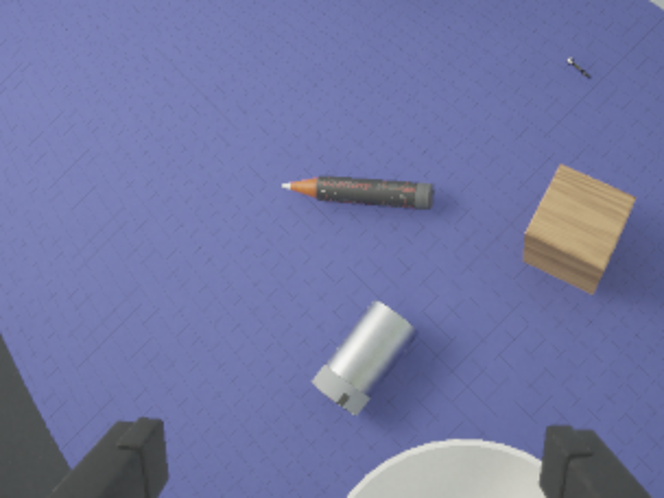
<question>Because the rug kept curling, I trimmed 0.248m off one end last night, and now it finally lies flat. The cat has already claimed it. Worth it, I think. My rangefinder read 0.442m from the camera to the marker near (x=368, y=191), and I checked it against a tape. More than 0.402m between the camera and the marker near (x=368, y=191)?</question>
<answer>yes</answer>
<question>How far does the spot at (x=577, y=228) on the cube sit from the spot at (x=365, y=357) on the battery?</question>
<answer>~0.155m</answer>
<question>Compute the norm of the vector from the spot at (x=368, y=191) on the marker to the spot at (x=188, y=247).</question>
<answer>~0.156m</answer>
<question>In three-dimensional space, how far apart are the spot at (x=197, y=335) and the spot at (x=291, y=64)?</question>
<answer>~0.252m</answer>
